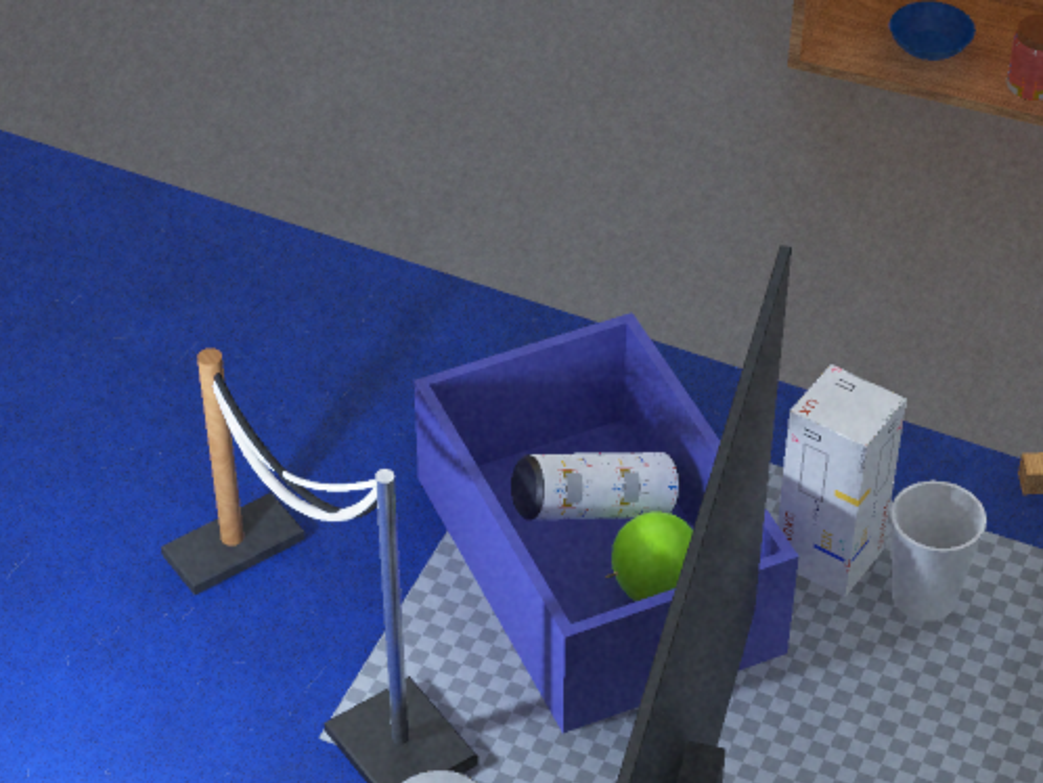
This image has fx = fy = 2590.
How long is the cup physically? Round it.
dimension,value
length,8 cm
8 cm.
